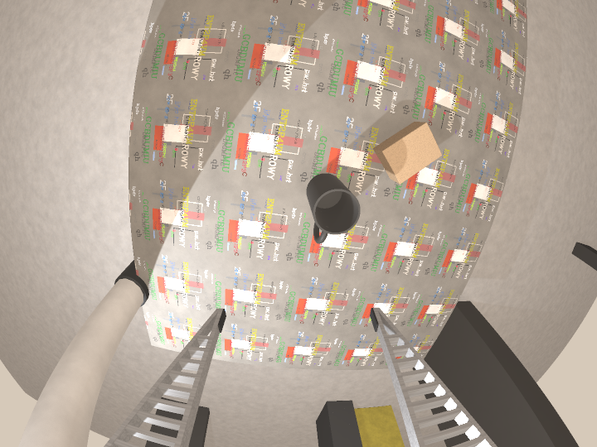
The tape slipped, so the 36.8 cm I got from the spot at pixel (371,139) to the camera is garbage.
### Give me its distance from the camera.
43.5 cm

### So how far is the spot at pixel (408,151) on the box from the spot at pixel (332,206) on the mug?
16.8 cm

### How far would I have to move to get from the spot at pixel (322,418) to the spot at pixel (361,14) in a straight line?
244.5 cm

